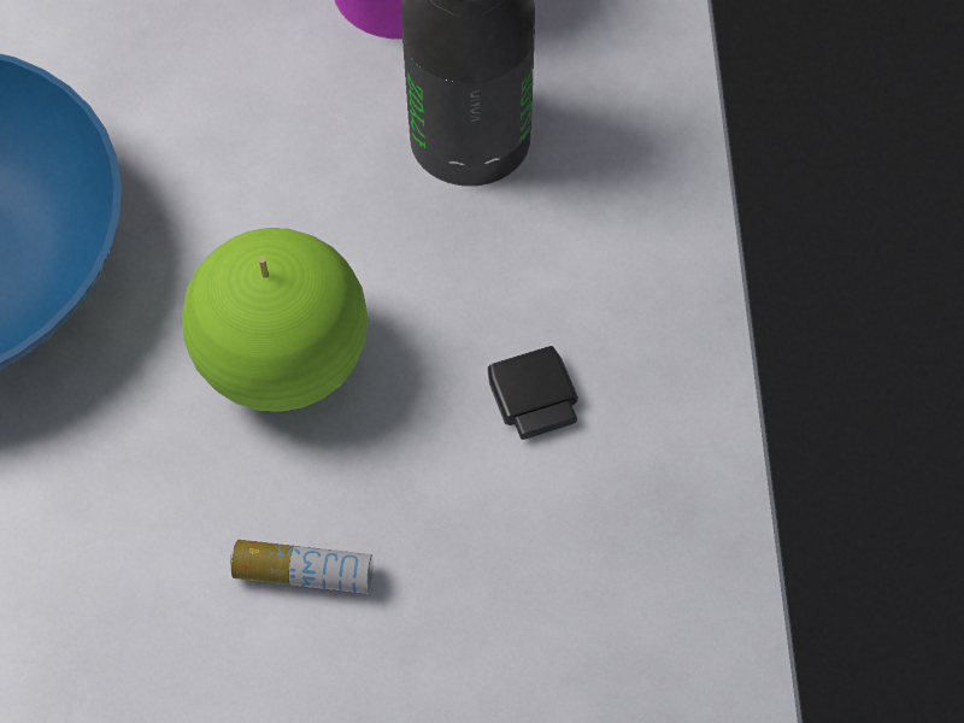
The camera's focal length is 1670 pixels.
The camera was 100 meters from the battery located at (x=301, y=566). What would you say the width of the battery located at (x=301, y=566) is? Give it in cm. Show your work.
100 meters can't be right, so I'll go by the picture.
Depth ≈ 60.0 cm
Endpoints: (299, 584), (303, 547)
Size in the image = sqrt((303 - 299)^2 + (584 - 547)^2) = 37 px
Actual size = depth * size in the image / focal length = 60.0 * 37 / 1670 = 1.3 cm
